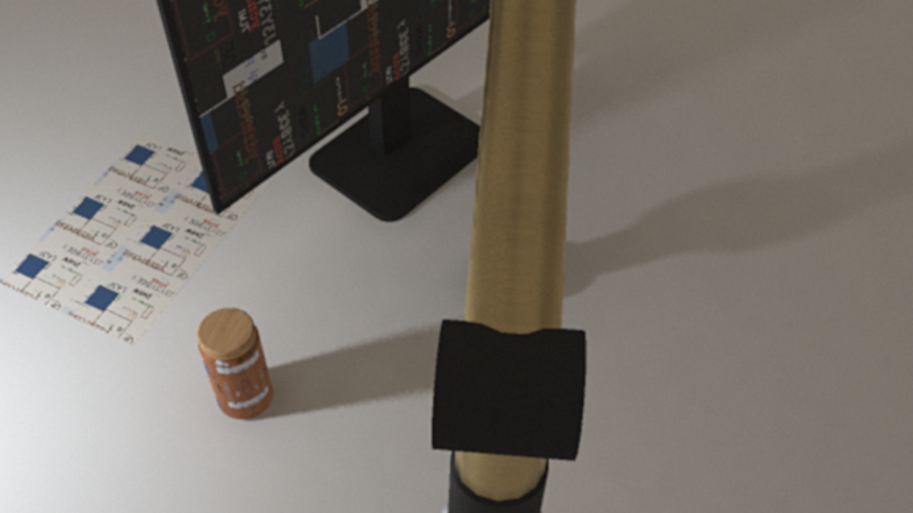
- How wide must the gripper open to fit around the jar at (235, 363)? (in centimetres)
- 6 cm.
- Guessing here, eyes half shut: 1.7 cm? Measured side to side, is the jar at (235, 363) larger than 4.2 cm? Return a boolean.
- True
